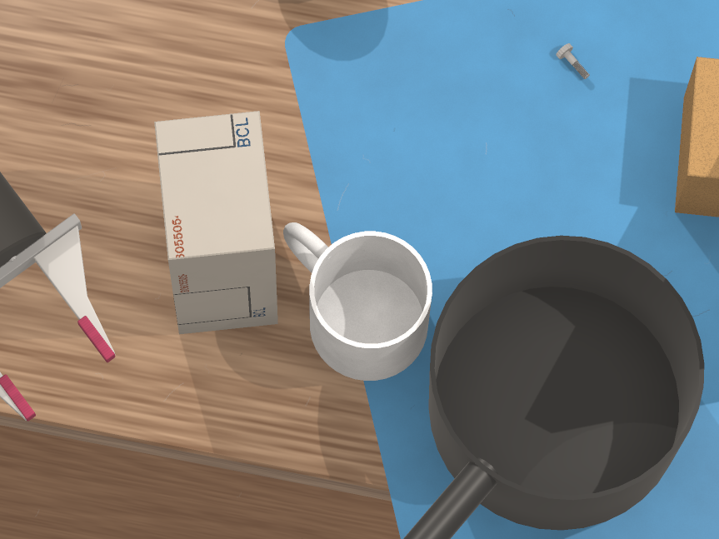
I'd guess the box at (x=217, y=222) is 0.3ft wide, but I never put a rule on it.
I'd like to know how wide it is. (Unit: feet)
Approx. 0.2ft.

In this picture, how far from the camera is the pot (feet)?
Approx. 6.6ft.

